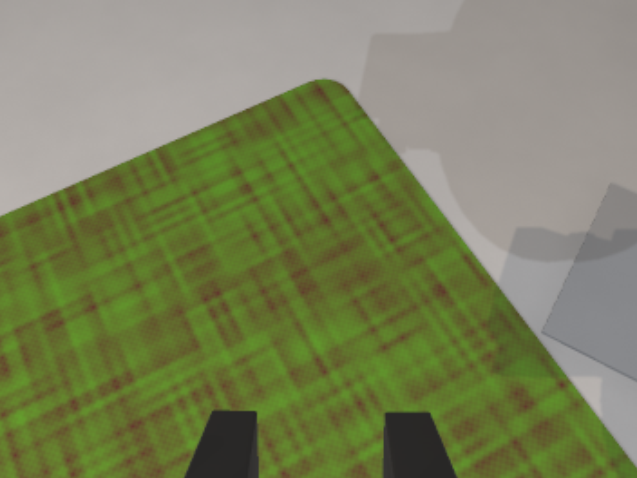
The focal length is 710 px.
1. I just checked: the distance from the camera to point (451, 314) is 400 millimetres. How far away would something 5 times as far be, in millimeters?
2000 millimetres
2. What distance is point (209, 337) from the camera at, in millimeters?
397 millimetres
